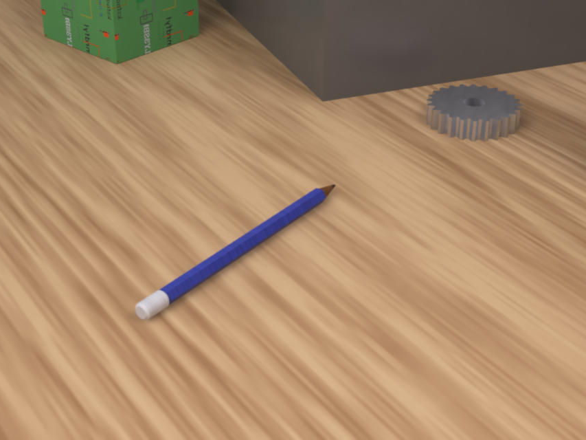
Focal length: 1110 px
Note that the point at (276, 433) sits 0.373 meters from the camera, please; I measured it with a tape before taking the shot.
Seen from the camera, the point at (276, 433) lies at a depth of 0.373 meters.
